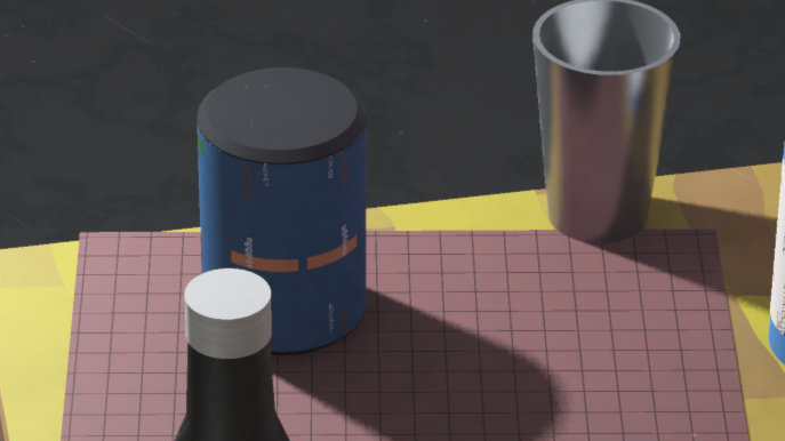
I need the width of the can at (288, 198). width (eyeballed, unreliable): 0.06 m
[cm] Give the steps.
Depth ~ 157.6 cm
Endpoints: (200, 211), (366, 211)
Span in the image = 366 - 200 = 166 px
Focal length ~ 3590 px
Real span = depth * span in the image / focal length = 157.6 * 166 / 3590 = 7.3 cm
